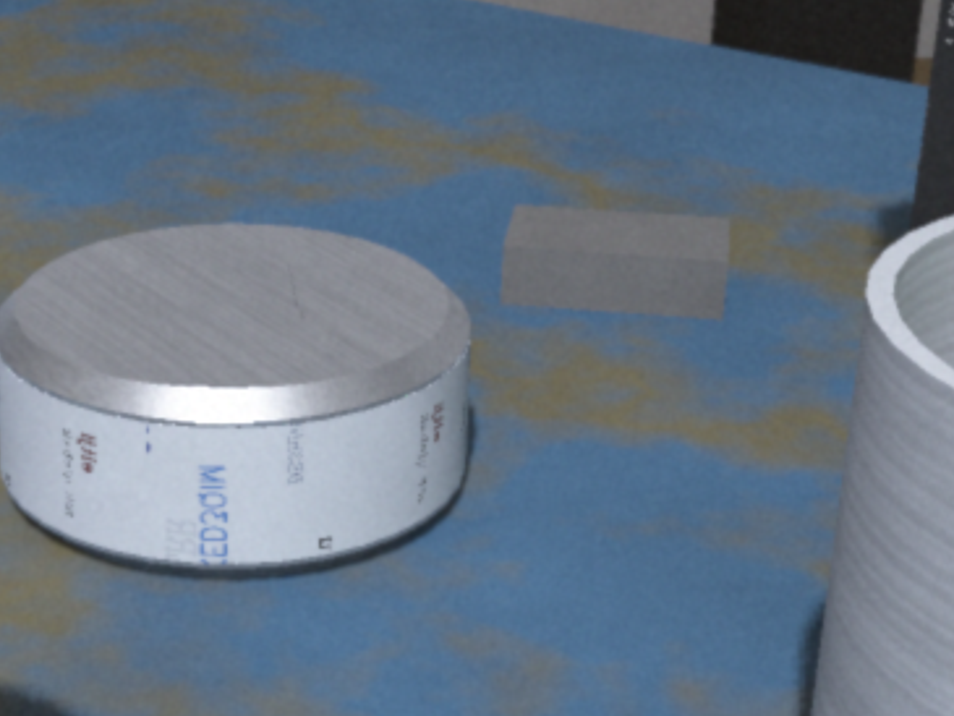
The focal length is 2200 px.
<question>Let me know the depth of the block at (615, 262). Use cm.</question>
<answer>approx. 47.1 centimeters</answer>
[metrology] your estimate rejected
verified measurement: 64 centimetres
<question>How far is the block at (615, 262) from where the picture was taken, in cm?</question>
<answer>64 centimeters</answer>
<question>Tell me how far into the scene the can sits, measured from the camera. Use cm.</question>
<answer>approx. 48.4 centimeters</answer>
